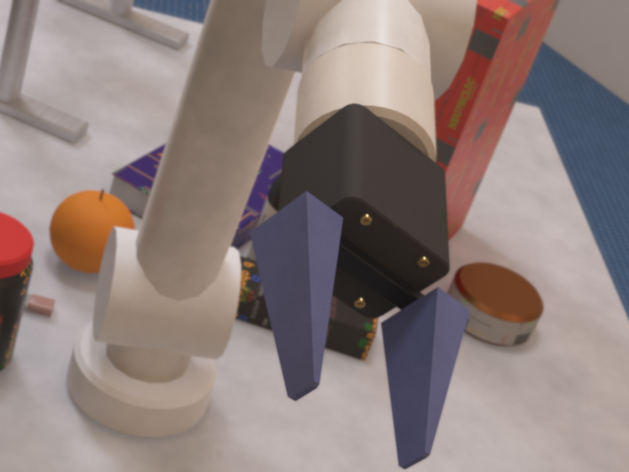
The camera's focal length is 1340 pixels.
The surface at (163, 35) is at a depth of 1470 mm.
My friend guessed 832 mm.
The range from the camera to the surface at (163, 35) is 1470 mm.
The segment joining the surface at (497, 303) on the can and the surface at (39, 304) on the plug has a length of 400 mm.
